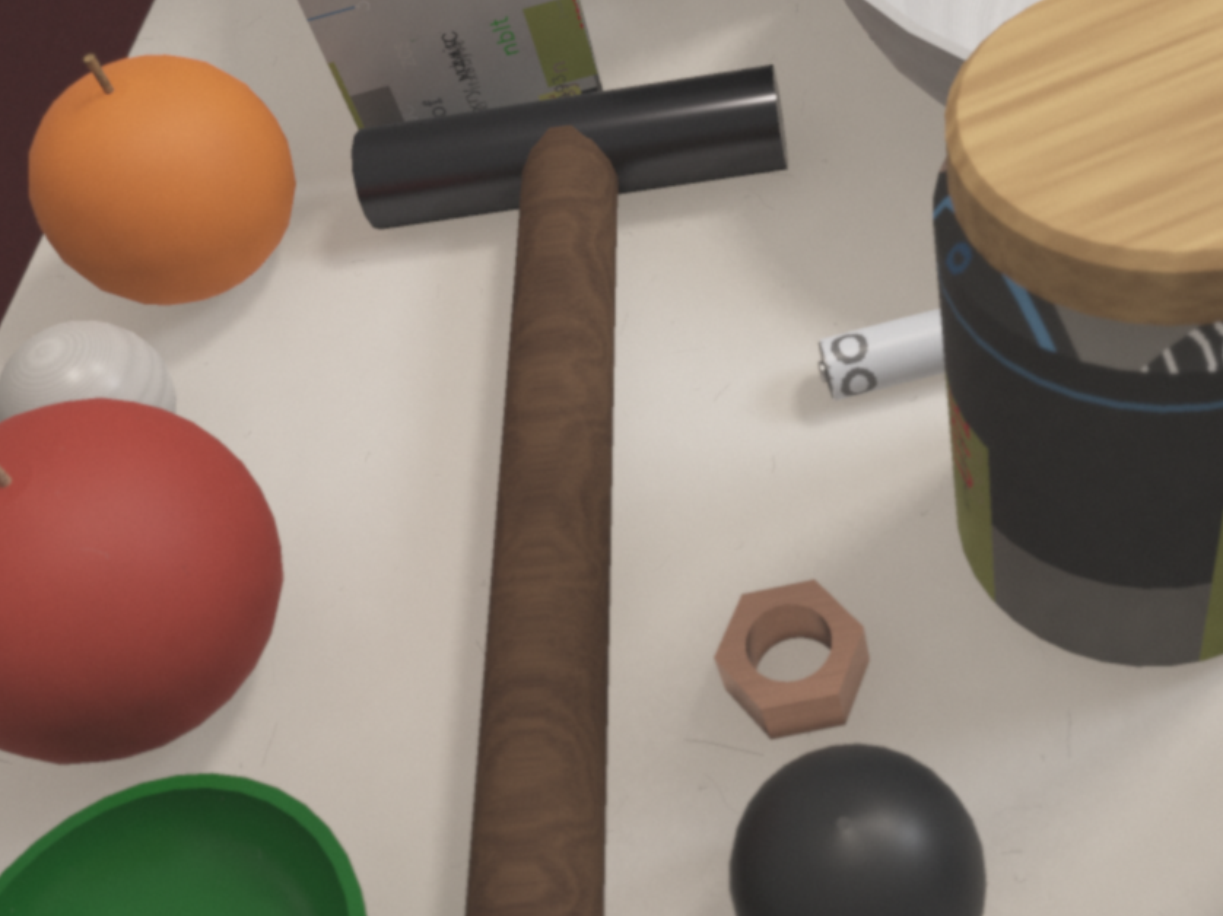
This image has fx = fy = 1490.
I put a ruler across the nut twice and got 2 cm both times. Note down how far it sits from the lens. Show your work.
Actual size ≈ 2.0 cm (given)
Opposite edges: (720, 674), (866, 644)
Size in pixels = √((866 - 720)² + (674 - 644)²) = 149 px
Distance = focal length × actual size / size in pixels = 1490 × 2.0 / 149 = 20.0 cm
